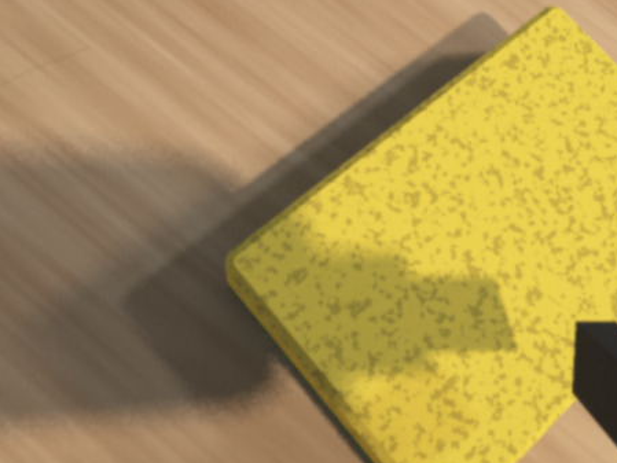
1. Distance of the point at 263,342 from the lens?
approximately 15.6 cm
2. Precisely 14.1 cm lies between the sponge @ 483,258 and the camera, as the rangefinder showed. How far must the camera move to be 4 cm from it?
10.1 cm
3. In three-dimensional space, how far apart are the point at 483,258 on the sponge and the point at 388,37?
approximately 7.7 cm
